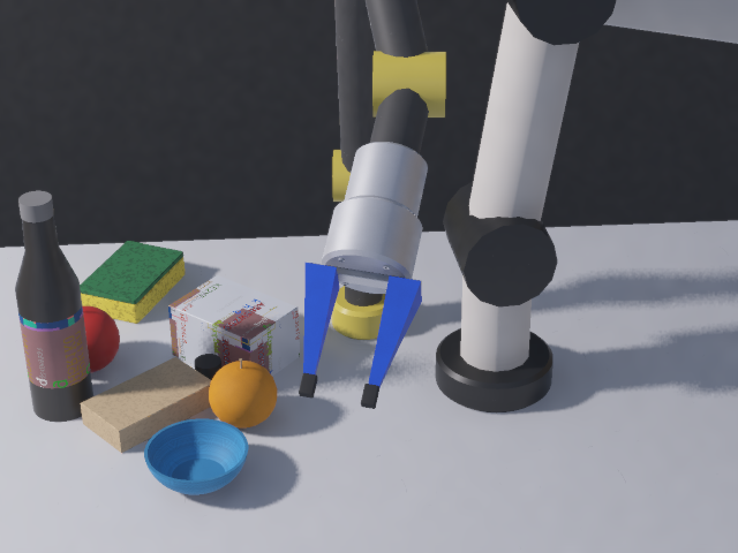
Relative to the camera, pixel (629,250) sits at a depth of 175.1 cm.
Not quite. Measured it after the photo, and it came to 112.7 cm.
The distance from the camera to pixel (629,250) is 112.7 cm.
